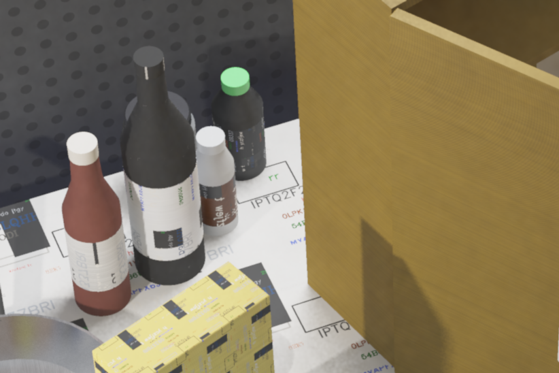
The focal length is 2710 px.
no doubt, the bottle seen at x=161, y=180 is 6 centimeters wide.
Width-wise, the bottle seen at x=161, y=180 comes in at 6 centimeters.
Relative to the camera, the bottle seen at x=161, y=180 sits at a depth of 222 centimeters.
